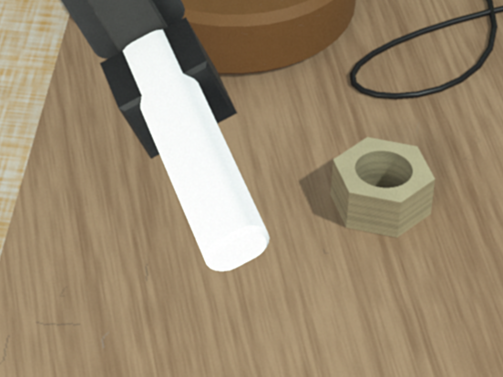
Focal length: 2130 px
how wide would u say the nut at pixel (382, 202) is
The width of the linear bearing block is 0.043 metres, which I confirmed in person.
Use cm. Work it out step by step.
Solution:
Distance from the camera: about 91.5 cm
Opposite edges: (332, 177), (432, 196)
Size in the image = sqrt((432 - 332)^2 + (196 - 177)^2) = 102 px
Physical size = distance from the camera * size in the image / focal length = 91.5 * 102 / 2130 = 4.4 cm
